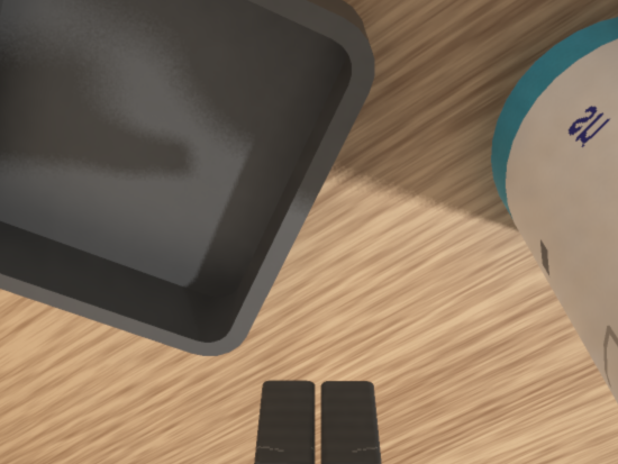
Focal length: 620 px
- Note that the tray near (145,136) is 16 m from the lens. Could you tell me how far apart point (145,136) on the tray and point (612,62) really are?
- 10.9 cm
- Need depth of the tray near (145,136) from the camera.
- 16 m can't be right. It looks like about 15.9 cm.
